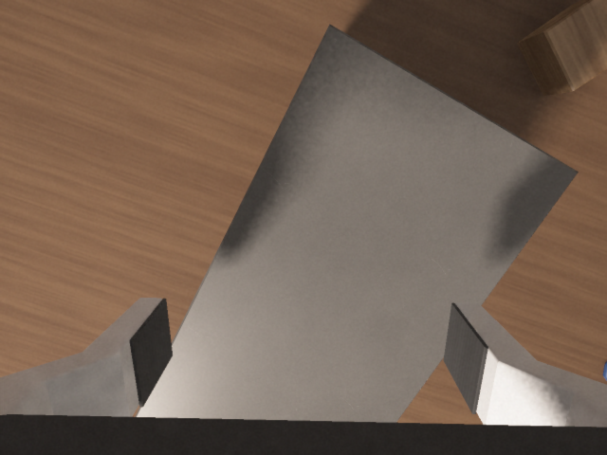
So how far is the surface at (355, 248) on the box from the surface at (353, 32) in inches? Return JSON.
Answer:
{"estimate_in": 5.2}
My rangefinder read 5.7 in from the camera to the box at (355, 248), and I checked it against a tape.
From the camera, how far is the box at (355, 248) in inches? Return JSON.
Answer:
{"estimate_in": 5.7}
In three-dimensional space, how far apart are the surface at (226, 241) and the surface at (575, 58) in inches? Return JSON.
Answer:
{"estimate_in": 7.7}
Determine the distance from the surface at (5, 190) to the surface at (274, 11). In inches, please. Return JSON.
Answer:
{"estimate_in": 7.8}
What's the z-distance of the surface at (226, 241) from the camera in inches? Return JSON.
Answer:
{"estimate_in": 5.7}
